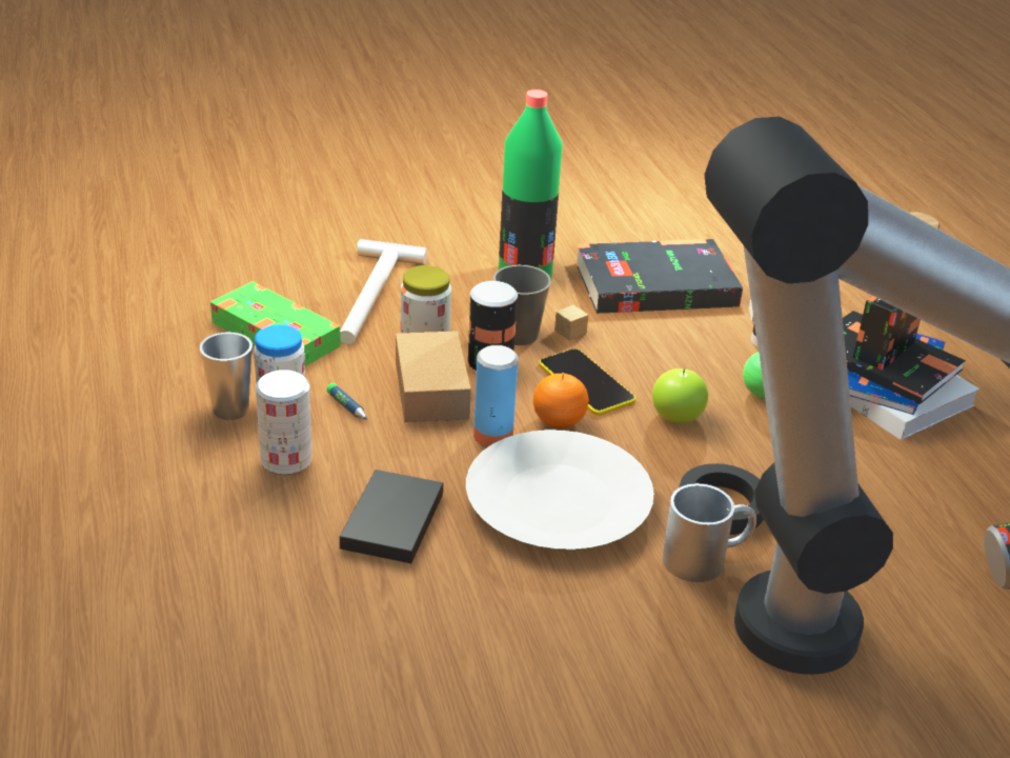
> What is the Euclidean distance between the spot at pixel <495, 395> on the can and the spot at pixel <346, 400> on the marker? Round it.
Around 0.2 metres.
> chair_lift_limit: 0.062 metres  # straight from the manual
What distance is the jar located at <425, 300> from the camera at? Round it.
The camera is 1.9 metres from the jar located at <425, 300>.
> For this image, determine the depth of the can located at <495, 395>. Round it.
Estimated at 1.7 metres.
